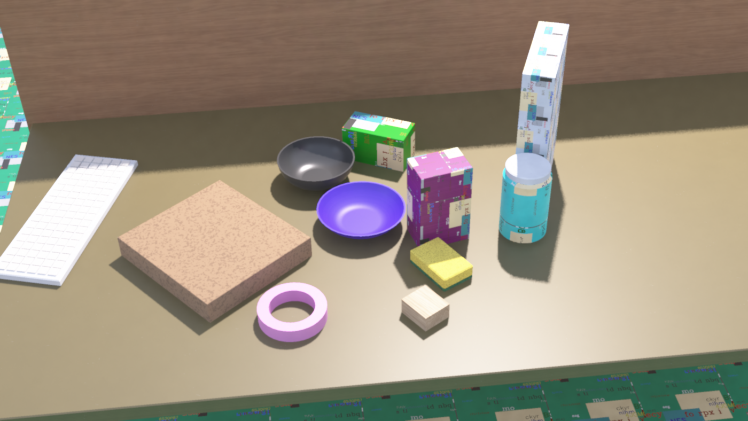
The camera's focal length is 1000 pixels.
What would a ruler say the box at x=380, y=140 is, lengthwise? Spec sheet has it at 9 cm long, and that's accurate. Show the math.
Actual size ≈ 9.0 cm, as given
No estimate is needed, so the answer is 9.0 cm.
